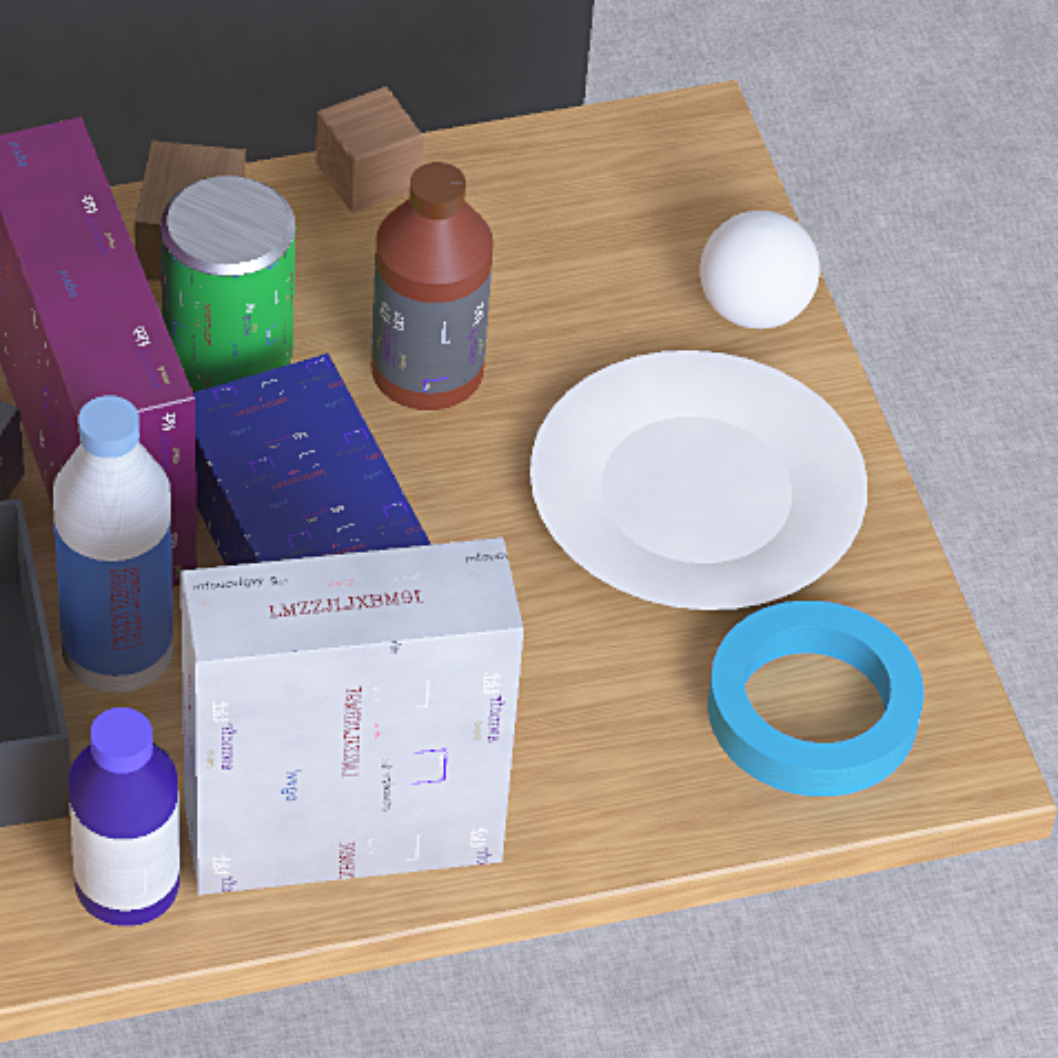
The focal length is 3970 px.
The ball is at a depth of 7.2 feet.
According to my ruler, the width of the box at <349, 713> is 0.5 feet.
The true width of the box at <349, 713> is 0.5 feet.
